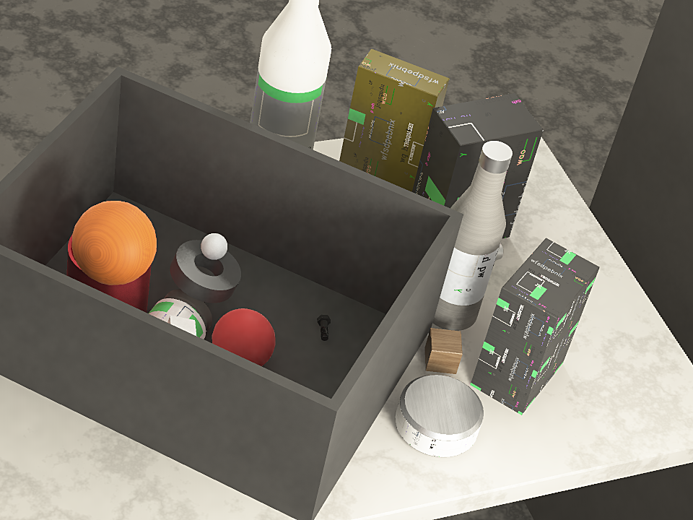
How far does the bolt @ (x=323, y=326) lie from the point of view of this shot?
1.63 meters
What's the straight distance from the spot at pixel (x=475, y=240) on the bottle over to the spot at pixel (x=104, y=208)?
0.38 meters
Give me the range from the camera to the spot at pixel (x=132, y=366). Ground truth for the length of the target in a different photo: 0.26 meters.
1.43 meters
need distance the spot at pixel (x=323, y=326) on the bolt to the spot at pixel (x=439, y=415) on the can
0.17 meters
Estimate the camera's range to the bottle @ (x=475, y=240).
1.58 meters
